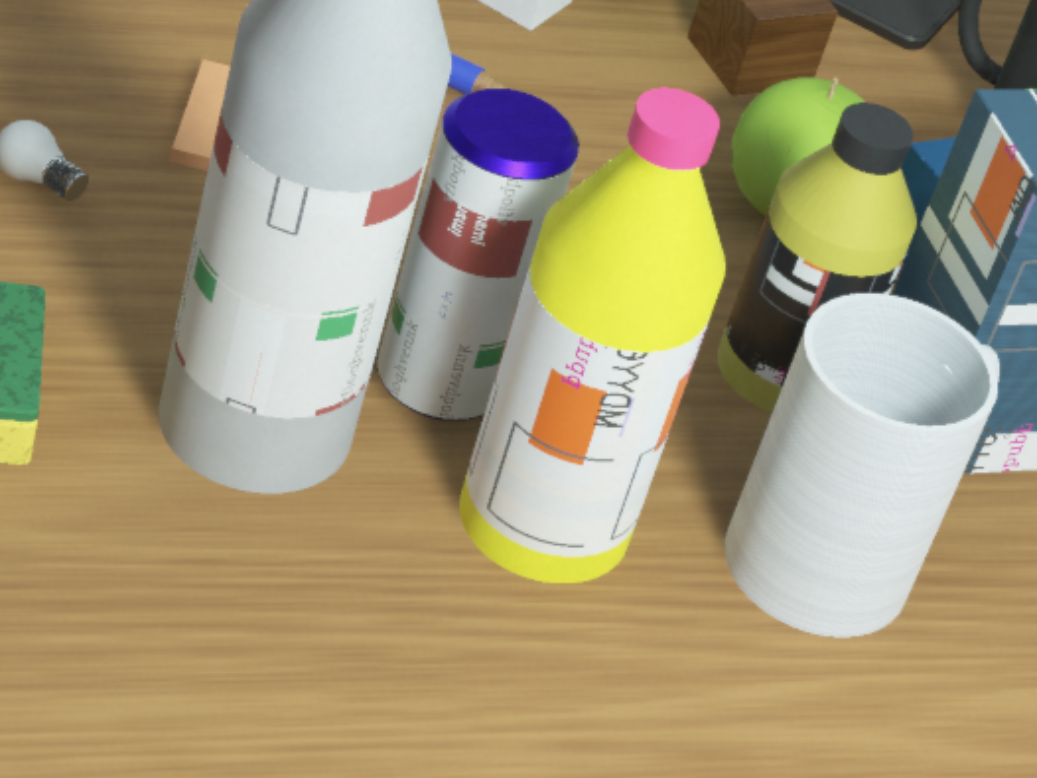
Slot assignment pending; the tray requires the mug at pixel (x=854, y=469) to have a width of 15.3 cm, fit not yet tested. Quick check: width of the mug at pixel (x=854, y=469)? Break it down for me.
Depth: about 111.1 cm
Edge pixels: (767, 429), (948, 501)
Size in pixels = sqrt((948 - 767)^2 + (501 - 429)^2) = 195 px
Focal length: about 2960 px
Physical size = depth * size in pixels / focal length = 111.1 * 195 / 2960 = 7.3 cm
